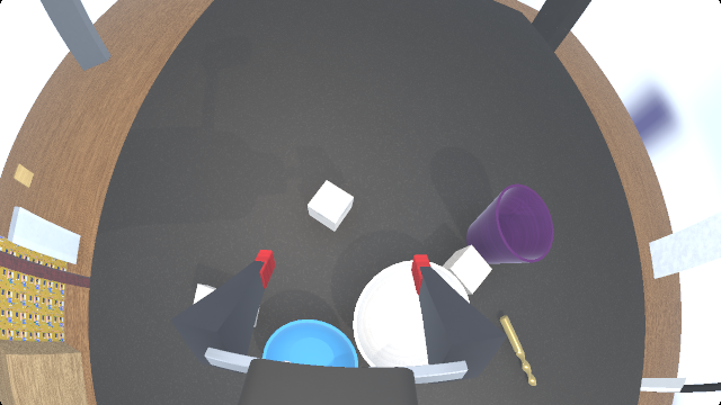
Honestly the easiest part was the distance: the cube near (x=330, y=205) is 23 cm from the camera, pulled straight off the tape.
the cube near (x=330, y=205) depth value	23 cm
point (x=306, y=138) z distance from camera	29 cm
